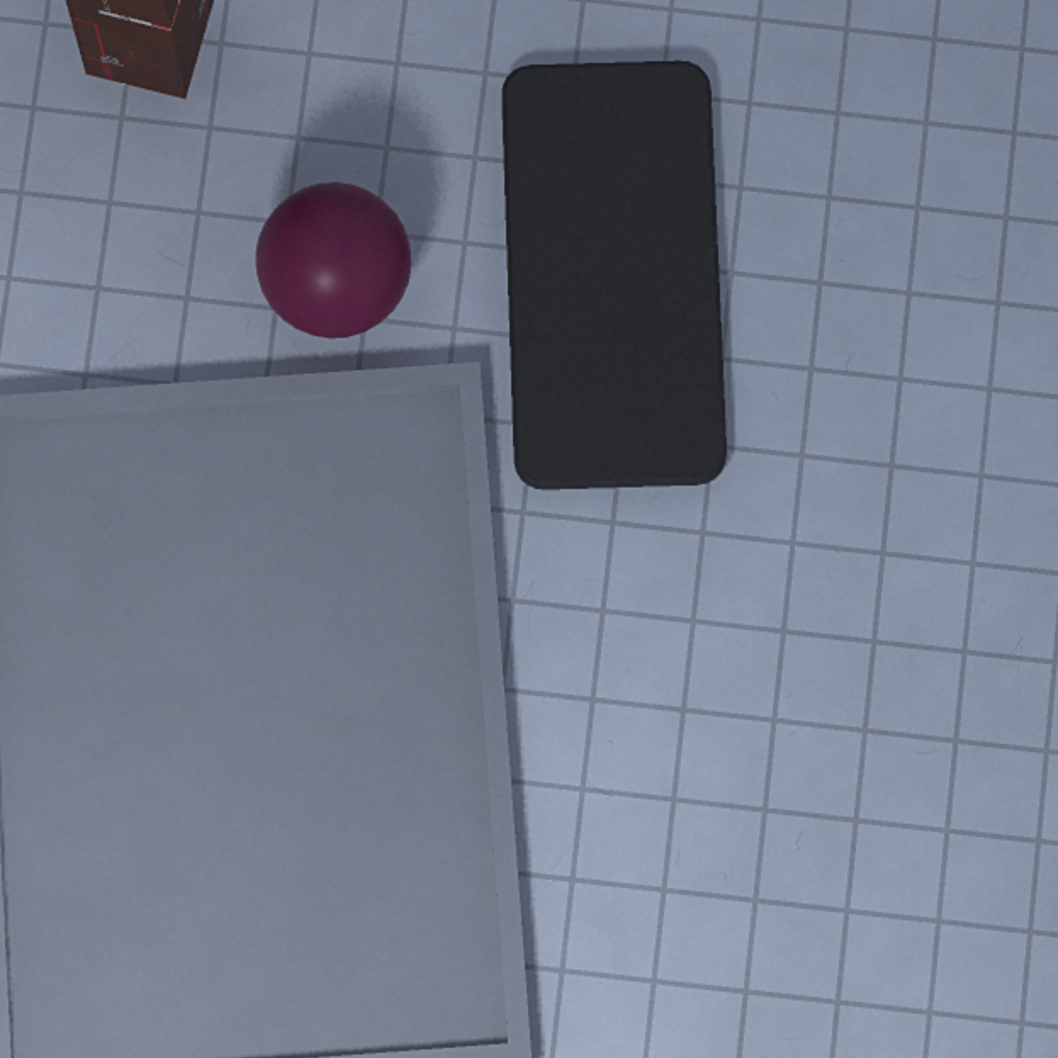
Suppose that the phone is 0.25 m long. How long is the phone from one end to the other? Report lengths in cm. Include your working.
Real size = 25.0 cm (as stated)
No estimate is needed, so the answer is 25.0 cm.
